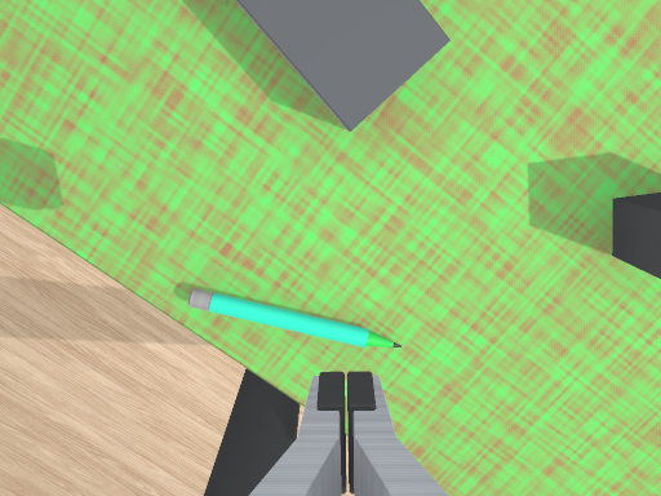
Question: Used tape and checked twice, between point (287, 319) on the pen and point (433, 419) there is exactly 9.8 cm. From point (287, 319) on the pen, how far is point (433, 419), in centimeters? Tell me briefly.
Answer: A string stretched from point (287, 319) on the pen to point (433, 419) would measure 9.8 centimetres.

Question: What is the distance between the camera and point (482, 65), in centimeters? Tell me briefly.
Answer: The z-distance from the camera to point (482, 65) is 22.3 centimetres.

